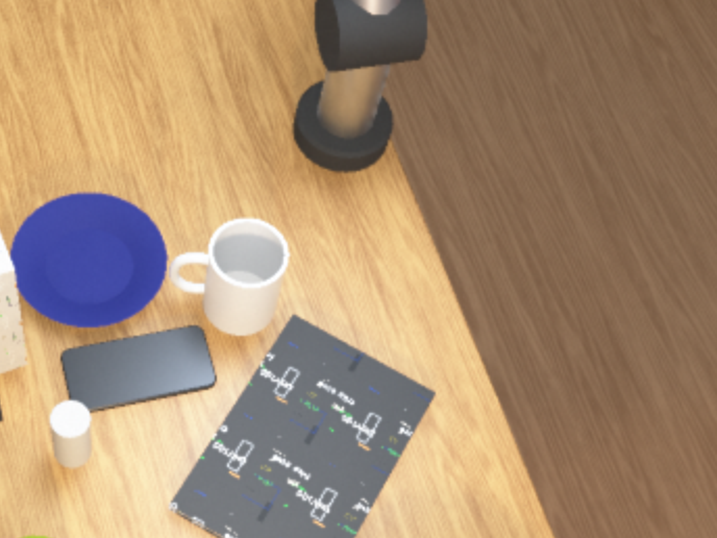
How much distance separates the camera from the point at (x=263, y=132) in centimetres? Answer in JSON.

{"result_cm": 138.4}

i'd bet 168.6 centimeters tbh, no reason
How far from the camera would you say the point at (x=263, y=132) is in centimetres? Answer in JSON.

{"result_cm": 138.4}

